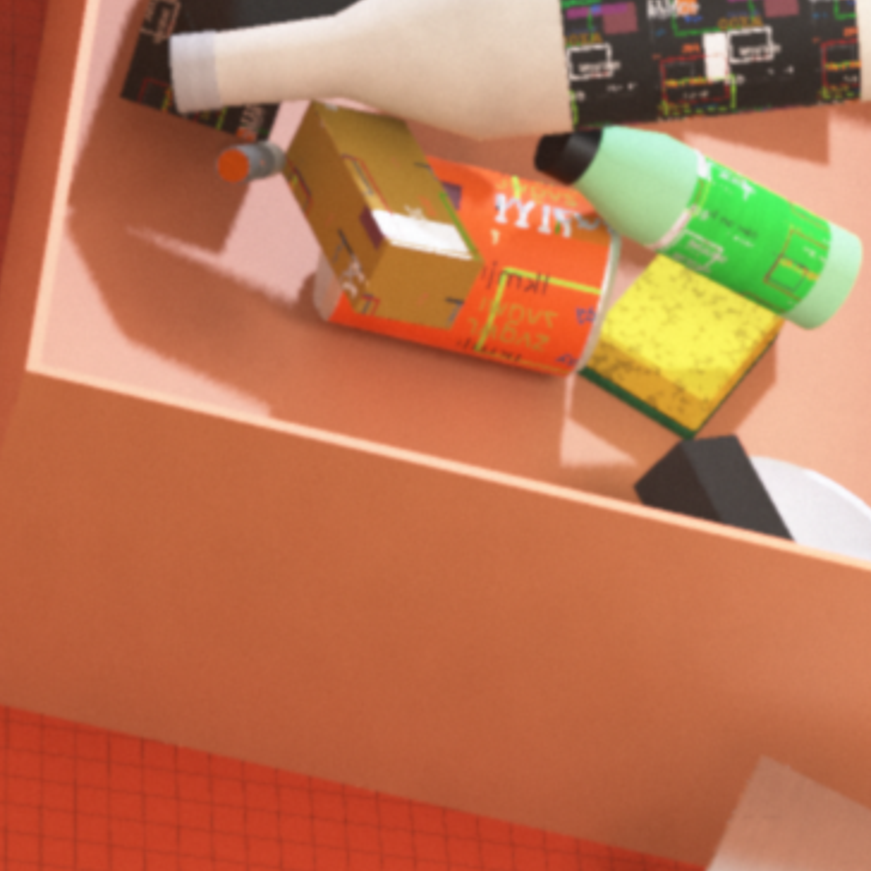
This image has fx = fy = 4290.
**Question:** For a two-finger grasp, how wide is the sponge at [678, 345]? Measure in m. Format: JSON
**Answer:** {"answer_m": 0.06}

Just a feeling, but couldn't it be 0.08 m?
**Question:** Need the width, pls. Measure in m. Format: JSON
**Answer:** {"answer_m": 0.06}

